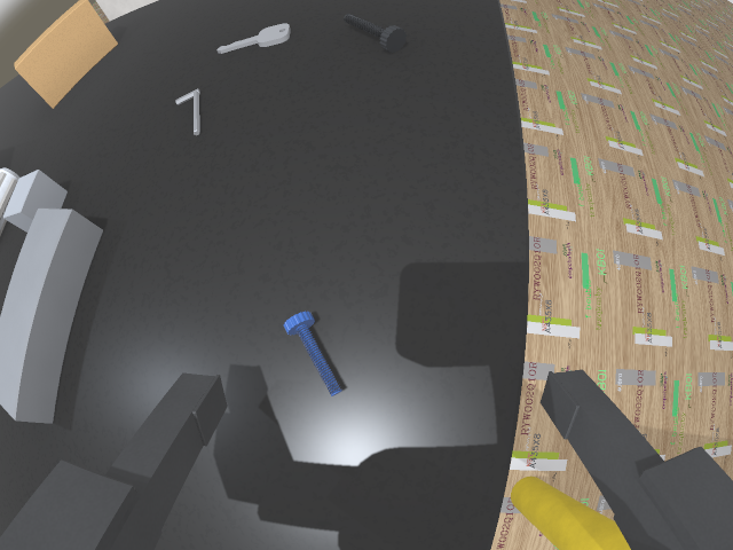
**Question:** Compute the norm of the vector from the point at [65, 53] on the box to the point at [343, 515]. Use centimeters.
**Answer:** 39.3 cm

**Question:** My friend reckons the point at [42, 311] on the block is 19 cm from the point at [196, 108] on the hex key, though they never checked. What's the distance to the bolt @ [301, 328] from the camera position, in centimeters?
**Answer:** 10.5 cm

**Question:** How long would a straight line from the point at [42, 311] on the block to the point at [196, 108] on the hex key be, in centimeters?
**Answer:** 12.6 cm

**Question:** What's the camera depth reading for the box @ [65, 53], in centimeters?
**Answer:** 18.4 cm

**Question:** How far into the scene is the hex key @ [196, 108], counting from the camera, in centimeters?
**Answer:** 15.4 cm

